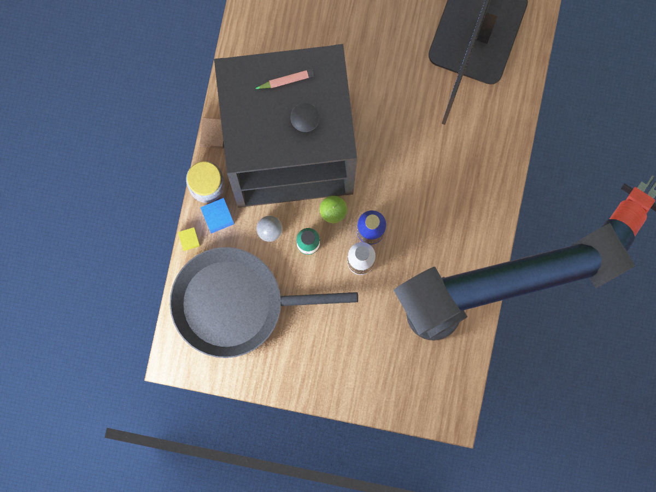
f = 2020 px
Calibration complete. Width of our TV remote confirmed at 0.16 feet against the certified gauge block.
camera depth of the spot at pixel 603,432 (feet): 16.7
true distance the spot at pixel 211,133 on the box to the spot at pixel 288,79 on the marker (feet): 1.7
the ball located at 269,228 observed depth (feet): 14.3
